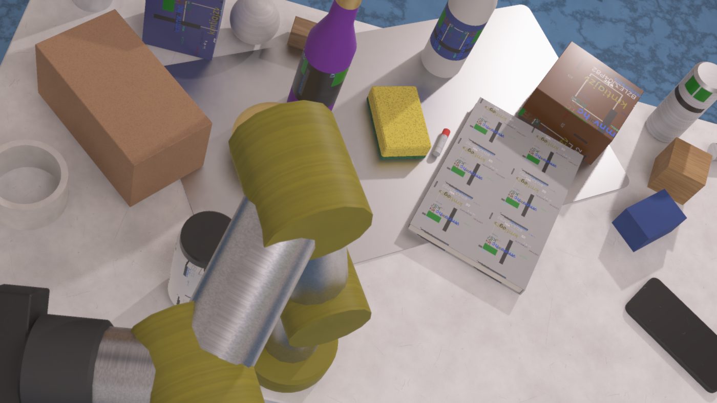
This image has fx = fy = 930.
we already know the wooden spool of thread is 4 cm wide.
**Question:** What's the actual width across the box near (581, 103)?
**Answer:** about 12 cm

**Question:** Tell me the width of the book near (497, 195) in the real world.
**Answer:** about 17 cm

